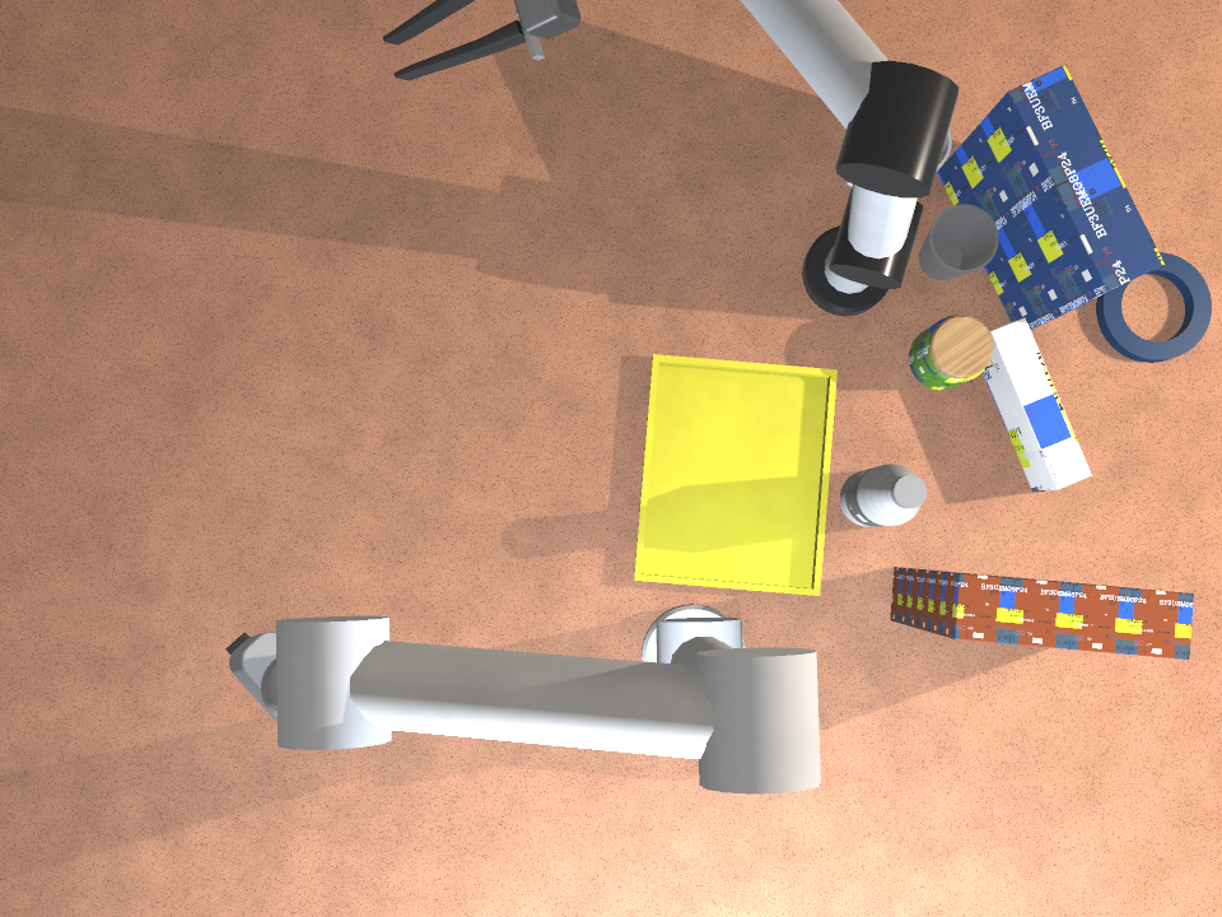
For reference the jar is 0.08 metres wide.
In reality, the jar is 0.08 metres wide.
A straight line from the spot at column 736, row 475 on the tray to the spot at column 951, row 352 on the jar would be 0.32 metres long.
